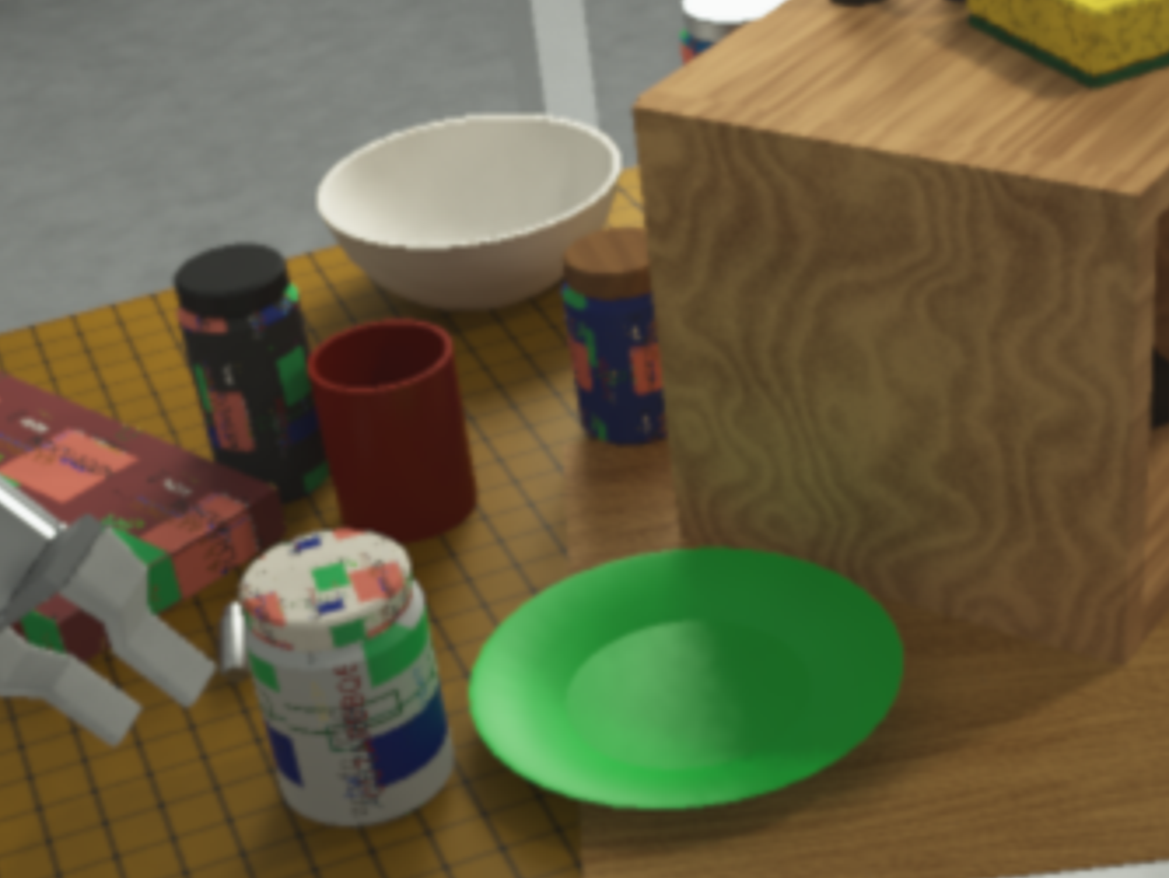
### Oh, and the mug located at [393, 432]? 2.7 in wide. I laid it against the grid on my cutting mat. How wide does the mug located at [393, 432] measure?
2.7 in

